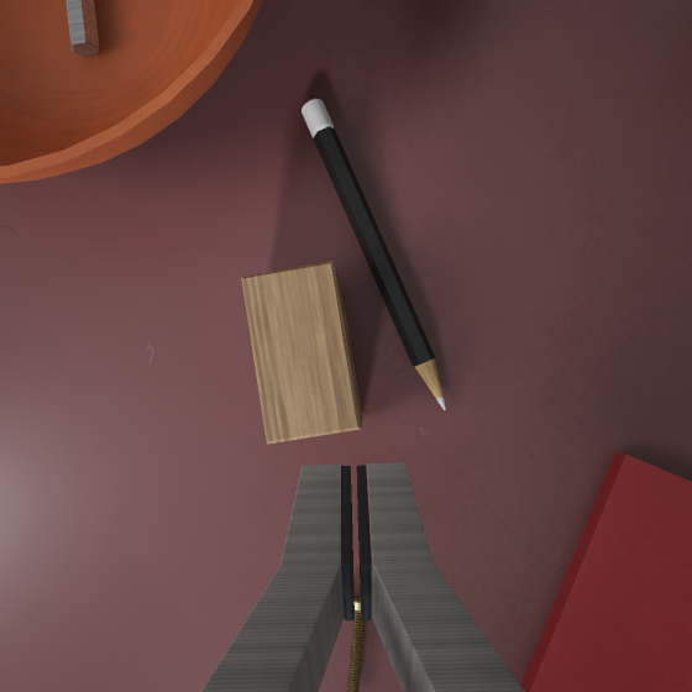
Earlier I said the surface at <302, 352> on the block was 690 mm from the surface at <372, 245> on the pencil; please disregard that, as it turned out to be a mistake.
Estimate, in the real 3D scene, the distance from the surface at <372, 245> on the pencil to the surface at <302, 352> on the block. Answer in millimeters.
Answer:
About 50 mm
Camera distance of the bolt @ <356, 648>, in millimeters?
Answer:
About 166 mm
